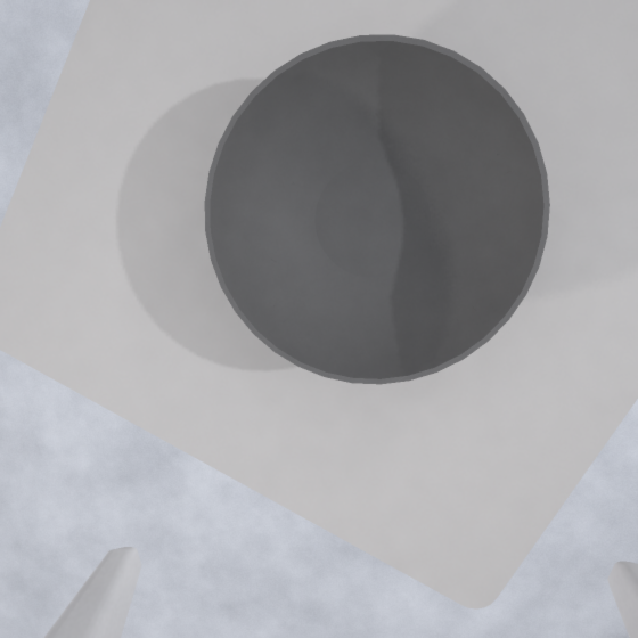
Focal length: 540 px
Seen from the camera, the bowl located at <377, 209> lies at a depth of 34 cm.
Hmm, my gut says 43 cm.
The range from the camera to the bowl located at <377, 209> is 34 cm.
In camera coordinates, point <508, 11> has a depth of 32 cm.
